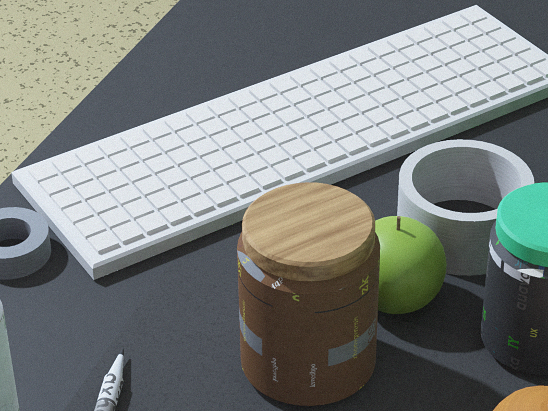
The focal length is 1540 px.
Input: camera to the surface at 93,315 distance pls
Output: The range from the camera to the surface at 93,315 is 40.7 inches.
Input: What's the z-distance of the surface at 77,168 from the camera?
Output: The surface at 77,168 sits 44.8 inches from the camera.
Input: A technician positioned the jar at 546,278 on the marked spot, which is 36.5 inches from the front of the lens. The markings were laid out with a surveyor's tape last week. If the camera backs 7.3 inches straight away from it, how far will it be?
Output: It works out to 43.8 inches.
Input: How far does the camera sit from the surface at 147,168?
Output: Seen from the camera, the surface at 147,168 lies at a depth of 44.9 inches.
